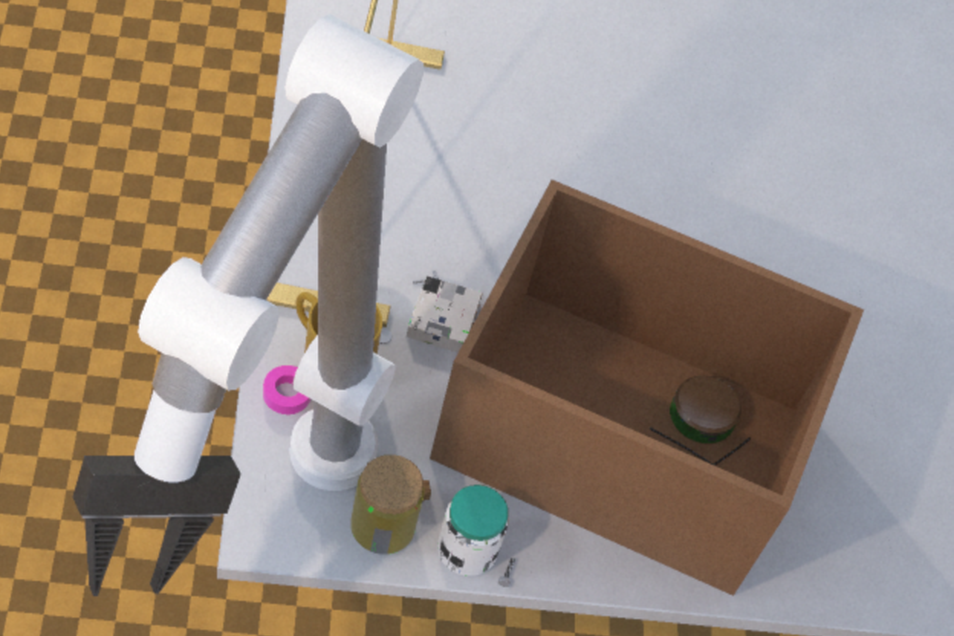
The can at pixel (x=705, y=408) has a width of 0.08 metres.
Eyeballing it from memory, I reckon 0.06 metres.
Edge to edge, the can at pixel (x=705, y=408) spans 0.08 metres.
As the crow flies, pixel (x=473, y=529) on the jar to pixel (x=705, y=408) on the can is 0.39 metres.
